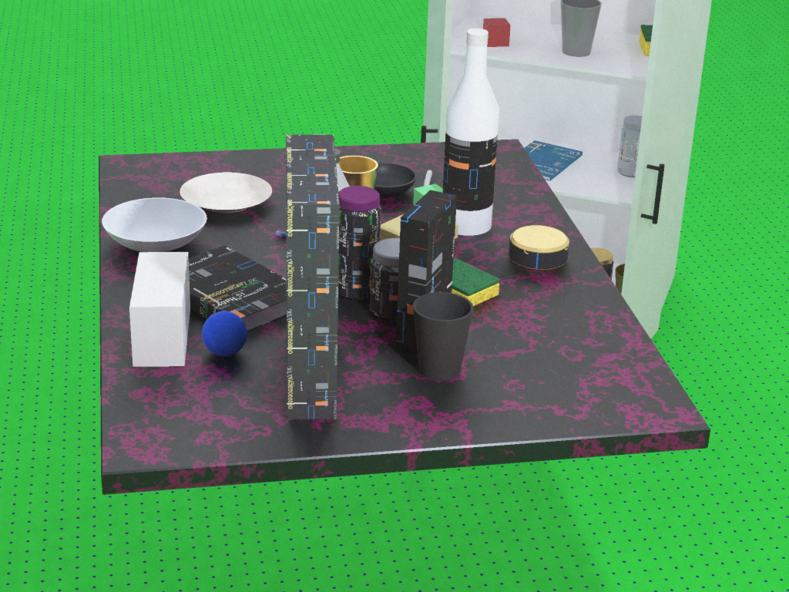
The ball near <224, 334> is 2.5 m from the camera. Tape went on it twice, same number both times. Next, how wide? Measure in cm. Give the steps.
Distance = 250.0 cm (given)
Endpoints: (202, 333), (246, 333)
Size in pixels = 246 − 202 = 44 px
Focal length ≈ 1480 px
True size = distance × size in pixels / focal length = 250.0 × 44 / 1480 = 7.4 cm
